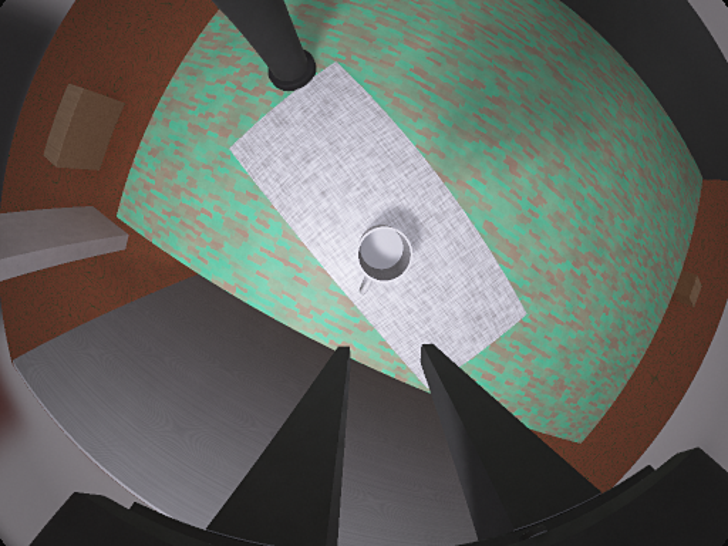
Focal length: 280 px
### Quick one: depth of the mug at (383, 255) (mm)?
487 millimeters

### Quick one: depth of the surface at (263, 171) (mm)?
463 millimeters

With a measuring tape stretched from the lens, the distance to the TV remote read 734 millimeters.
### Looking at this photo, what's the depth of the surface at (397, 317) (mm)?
514 millimeters

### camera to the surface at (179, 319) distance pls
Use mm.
782 millimeters

